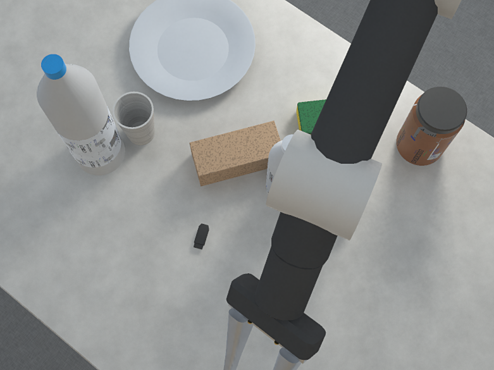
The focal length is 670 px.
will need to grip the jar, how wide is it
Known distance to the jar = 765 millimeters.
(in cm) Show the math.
Depth = 76.5 cm (given)
Edge pixels: (410, 110), (451, 141)
Apparent size = sqrt((451 - 410)^2 + (141 - 110)^2) = 51 px
Real size = depth * apparent size / focal length = 76.5 * 51 / 670 = 5.8 cm
